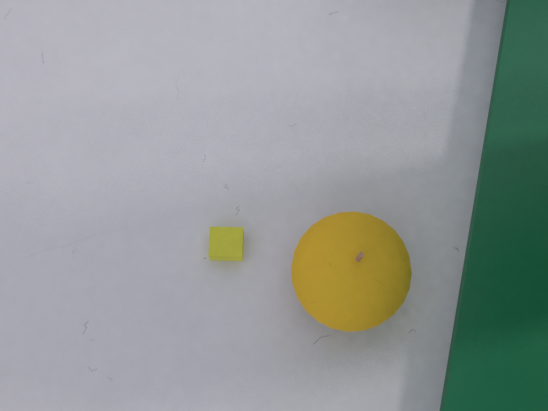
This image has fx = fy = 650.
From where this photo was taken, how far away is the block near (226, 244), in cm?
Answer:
Its depth is about 35.5cm.
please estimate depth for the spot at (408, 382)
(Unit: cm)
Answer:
Maybe 34.6cm.
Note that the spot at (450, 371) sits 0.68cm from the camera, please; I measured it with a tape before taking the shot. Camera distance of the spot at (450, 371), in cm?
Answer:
I think there's been a mix-up: it looks like 34cm, not 0.68cm.
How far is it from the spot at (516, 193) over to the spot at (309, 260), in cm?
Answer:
It comes to 13.7cm.
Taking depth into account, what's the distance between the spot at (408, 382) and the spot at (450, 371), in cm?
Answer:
2.3cm
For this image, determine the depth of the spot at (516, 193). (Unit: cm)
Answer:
About 36.9cm from the camera.
